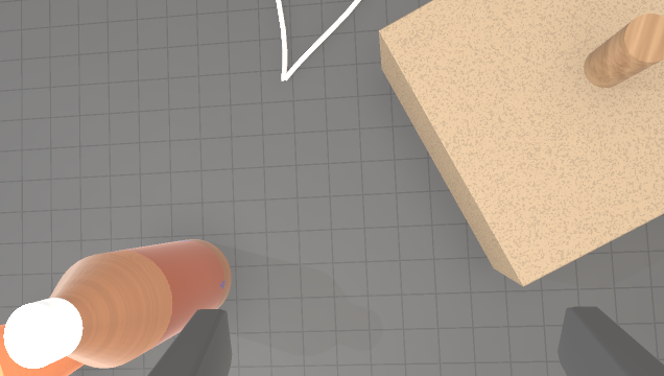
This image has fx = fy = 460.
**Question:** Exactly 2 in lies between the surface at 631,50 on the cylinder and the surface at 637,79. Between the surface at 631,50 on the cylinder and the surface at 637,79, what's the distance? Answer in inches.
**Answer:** 2 in

